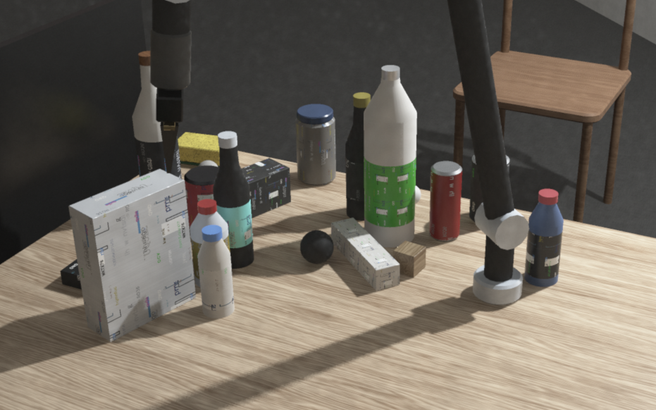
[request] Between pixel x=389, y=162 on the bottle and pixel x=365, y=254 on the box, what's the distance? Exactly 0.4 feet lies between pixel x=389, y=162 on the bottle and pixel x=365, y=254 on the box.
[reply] 0.4 feet
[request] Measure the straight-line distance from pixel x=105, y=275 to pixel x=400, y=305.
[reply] 1.2 feet
